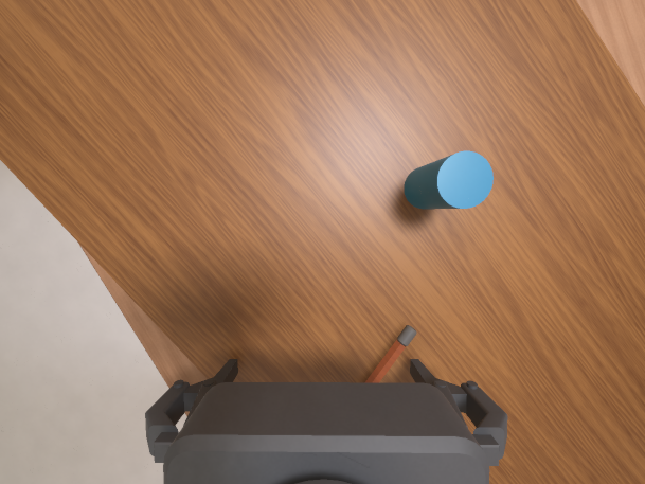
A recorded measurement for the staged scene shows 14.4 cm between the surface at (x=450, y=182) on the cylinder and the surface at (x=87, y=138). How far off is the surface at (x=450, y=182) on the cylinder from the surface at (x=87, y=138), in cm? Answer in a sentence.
It comes to 14.4 cm.
